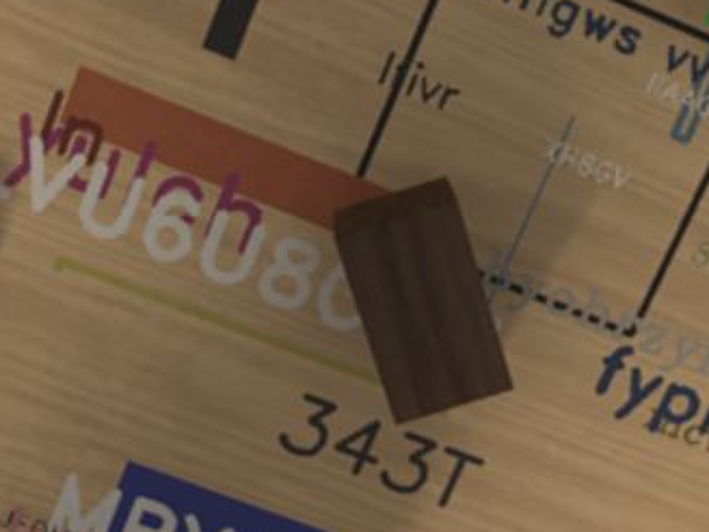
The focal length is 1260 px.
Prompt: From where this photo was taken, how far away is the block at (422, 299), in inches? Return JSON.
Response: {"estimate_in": 9.9}

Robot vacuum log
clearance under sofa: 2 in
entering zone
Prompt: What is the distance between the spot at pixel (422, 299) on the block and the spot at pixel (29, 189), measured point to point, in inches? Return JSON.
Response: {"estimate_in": 3.5}

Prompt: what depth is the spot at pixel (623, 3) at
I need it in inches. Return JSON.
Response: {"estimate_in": 10.3}

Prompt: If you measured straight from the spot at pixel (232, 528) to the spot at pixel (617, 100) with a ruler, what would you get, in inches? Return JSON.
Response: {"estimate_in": 5.1}

